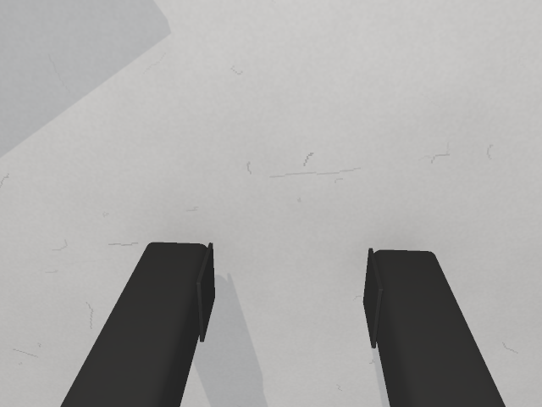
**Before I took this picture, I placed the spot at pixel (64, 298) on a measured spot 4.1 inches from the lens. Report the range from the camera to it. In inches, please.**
4.1

